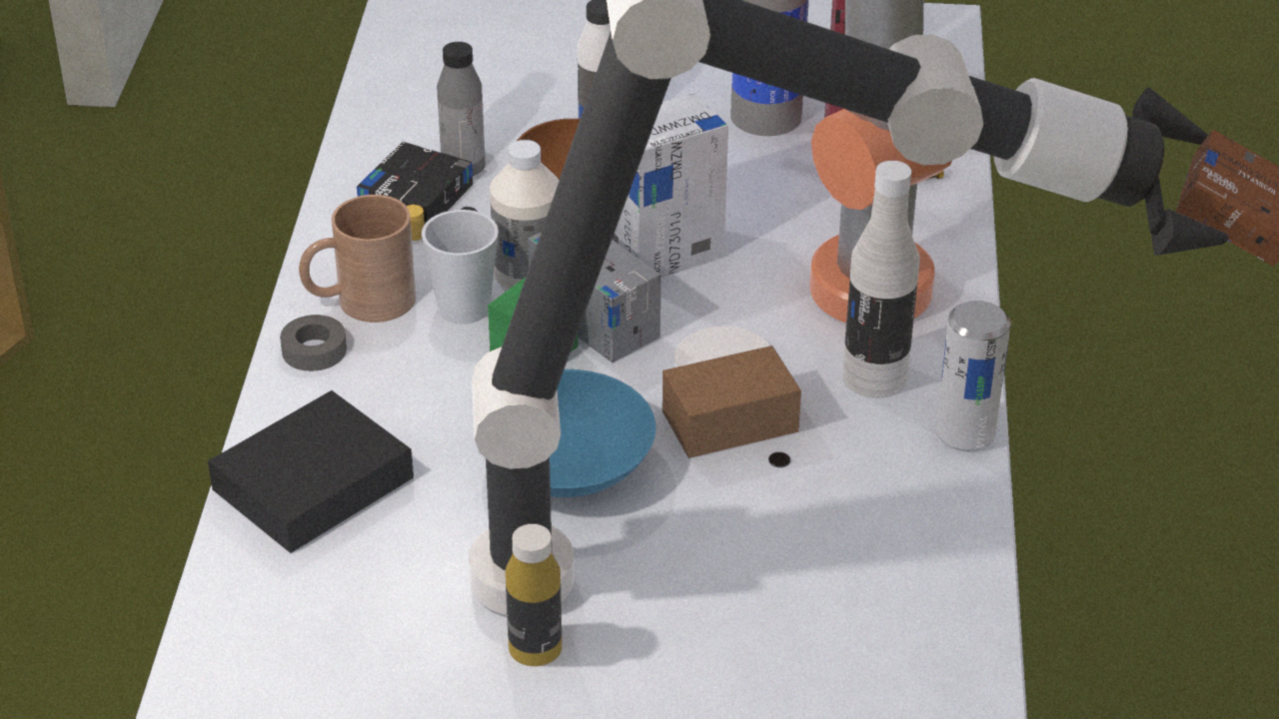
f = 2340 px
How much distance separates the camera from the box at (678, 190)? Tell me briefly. Maybe 2.21 metres.
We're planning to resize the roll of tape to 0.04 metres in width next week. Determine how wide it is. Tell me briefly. Something like 0.06 metres.
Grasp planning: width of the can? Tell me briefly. Approximately 0.05 metres.
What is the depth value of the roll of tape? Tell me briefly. 2.15 metres or so.
